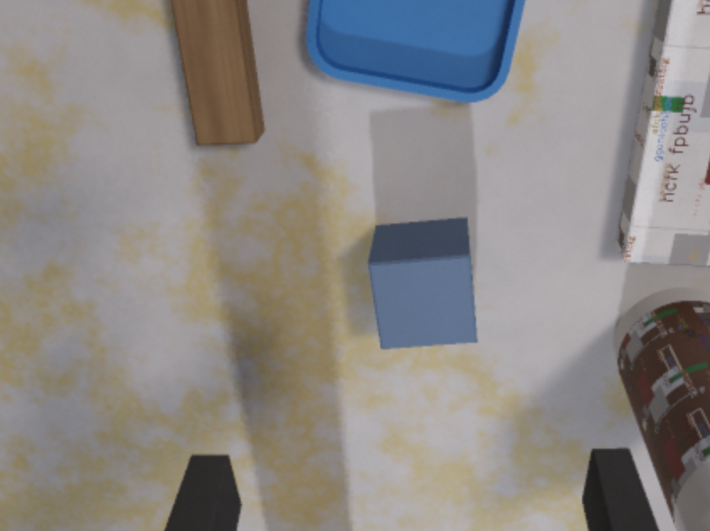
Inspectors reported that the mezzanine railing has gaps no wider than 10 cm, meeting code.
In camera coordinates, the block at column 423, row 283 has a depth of 36 cm.
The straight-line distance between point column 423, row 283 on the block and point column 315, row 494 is 19 cm.
